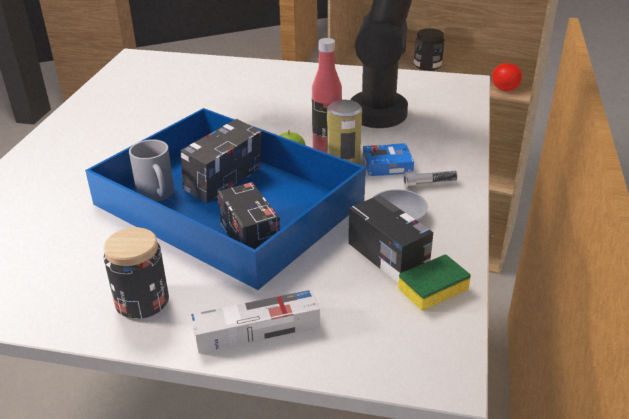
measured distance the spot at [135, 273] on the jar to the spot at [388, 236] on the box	379 mm
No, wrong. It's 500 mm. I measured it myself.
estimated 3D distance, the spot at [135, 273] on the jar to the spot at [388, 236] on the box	500 mm
